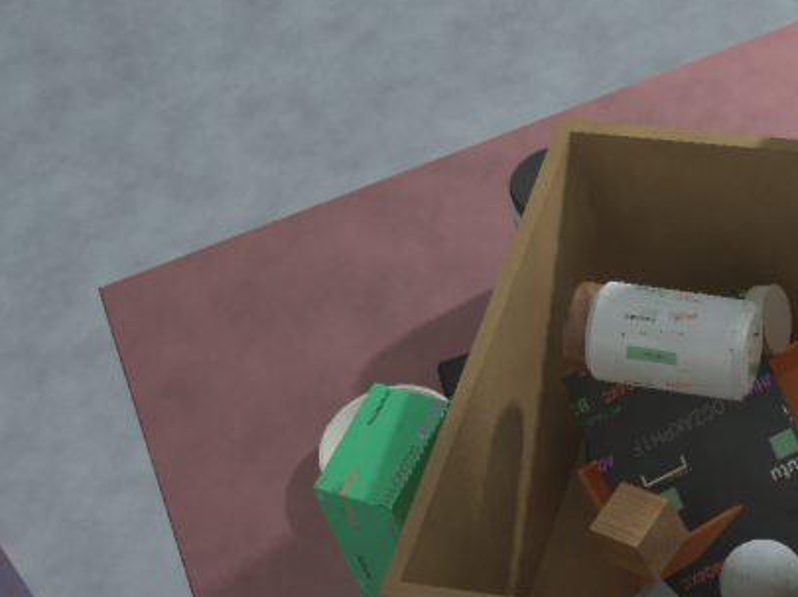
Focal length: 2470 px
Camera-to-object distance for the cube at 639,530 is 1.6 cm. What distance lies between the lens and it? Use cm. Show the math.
1.6 cm can't be right, so I'll go by the picture.
Real size ≈ 5.5 cm
Edge pixels: (603, 506), (674, 553)
Size in the image = √((674 - 603)² + (553 - 506)²) = 85 px
Depth = focal length · real size / size in the image = 2470 · 5.5 / 85 = 159.8 cm
